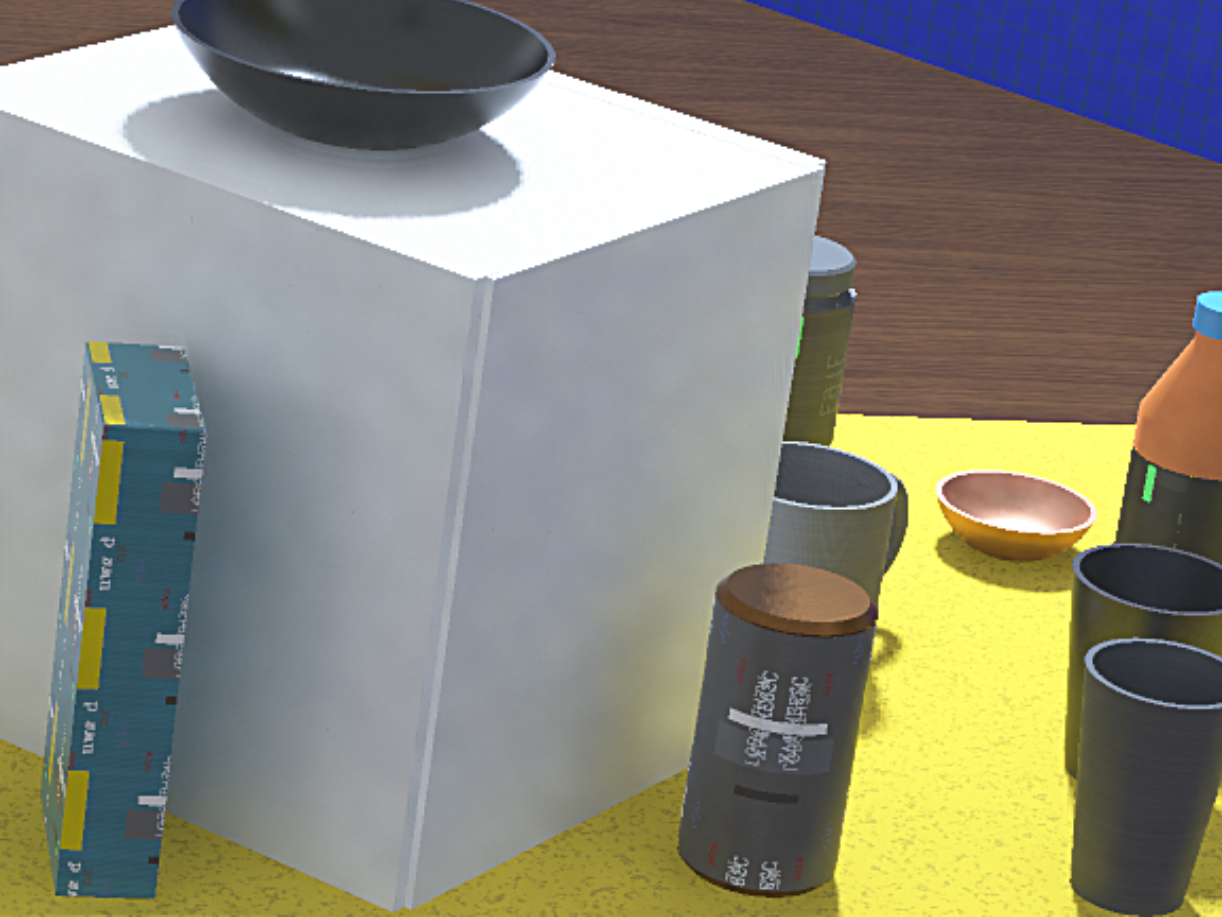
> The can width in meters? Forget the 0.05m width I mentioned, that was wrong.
Width-wise, the can comes in at 0.06m.
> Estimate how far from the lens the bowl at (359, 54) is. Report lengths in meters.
The camera depth at the bowl at (359, 54) is 1.95m.
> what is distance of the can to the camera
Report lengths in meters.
The distance between the lens and the can is 1.86m.
